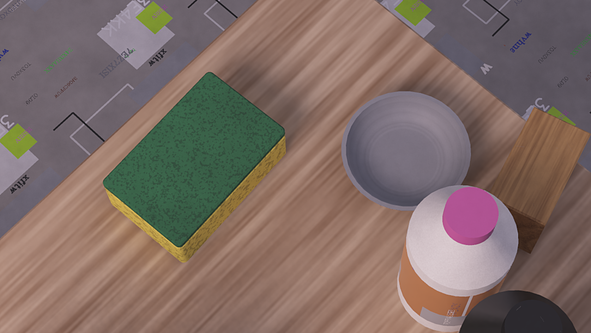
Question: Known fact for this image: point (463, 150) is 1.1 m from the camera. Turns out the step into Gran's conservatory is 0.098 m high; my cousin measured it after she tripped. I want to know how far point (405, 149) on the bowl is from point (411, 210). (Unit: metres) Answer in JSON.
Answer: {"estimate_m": 0.07}

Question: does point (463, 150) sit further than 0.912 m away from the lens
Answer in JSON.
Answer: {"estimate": true}

